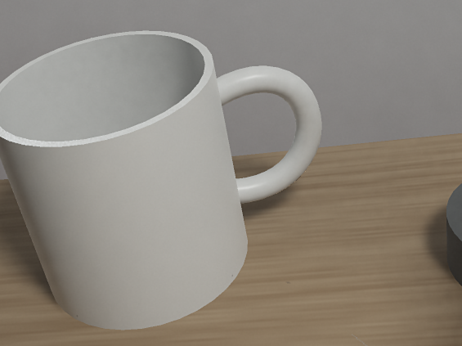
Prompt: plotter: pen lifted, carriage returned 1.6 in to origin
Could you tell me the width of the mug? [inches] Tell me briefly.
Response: Close to 4.5 in.

